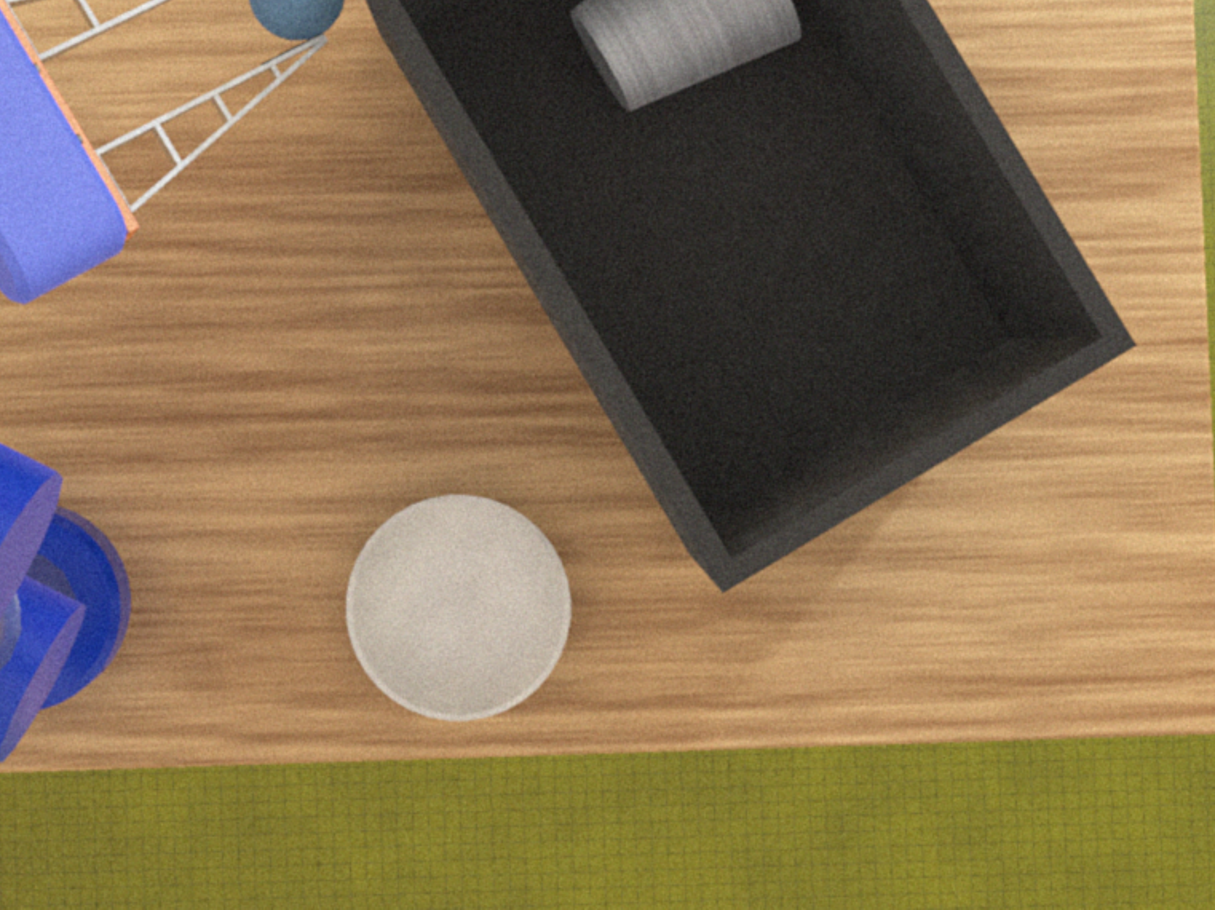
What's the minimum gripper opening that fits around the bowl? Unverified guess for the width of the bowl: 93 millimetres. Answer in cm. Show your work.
Depth ≈ 102.8 cm
Endpoints: (347, 607), (569, 607)
Size in pixels = 569 − 347 = 222 px
Focal length ≈ 2130 px
Real size = depth × size in pixels ÷ focal length = 102.8 × 222 ÷ 2130 = 10.7 cm
